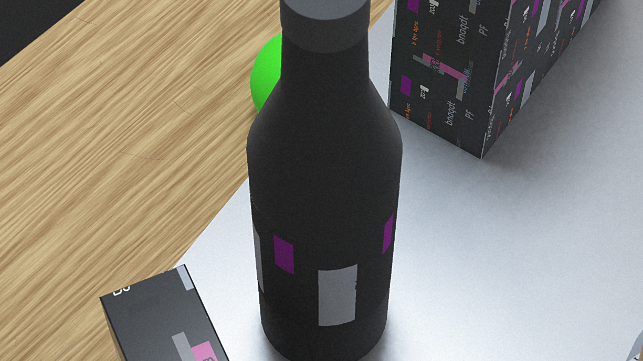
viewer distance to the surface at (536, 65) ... 66 cm
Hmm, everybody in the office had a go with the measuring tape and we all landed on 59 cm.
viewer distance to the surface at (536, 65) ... 59 cm
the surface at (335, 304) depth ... 48.6 cm
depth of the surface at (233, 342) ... 54.1 cm
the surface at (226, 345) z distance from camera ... 54 cm
